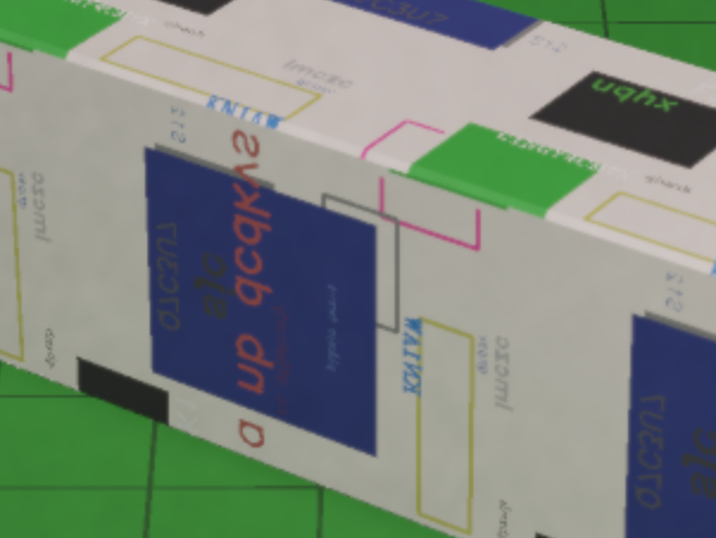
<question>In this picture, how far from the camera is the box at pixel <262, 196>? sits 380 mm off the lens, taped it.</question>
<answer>380 mm</answer>
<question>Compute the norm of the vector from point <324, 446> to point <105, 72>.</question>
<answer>44 mm</answer>
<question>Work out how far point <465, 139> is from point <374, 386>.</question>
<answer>28 mm</answer>
